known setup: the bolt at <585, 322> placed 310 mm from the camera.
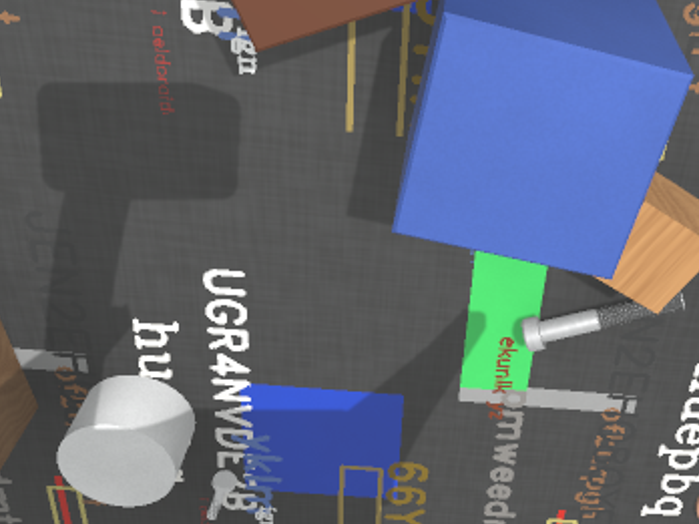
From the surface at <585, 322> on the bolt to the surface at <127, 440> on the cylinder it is 169 mm.
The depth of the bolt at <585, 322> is 310 mm.
